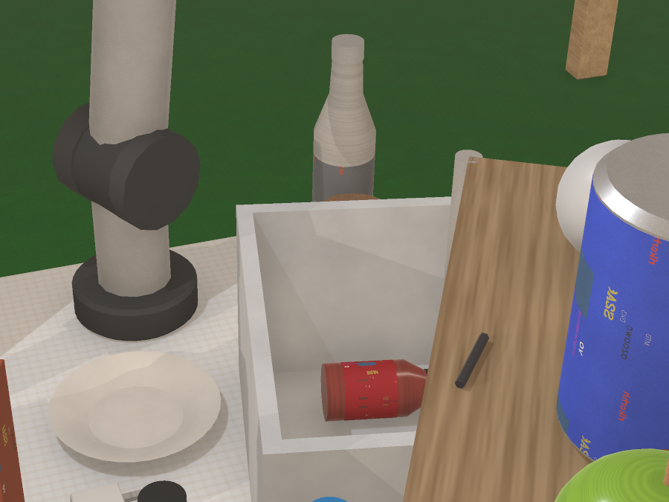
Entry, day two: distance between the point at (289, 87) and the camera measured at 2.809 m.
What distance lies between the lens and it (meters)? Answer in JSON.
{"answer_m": 2.809}
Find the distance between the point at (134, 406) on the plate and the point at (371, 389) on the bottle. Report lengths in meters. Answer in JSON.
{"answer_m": 0.174}
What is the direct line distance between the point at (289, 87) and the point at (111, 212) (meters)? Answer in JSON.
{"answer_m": 1.886}
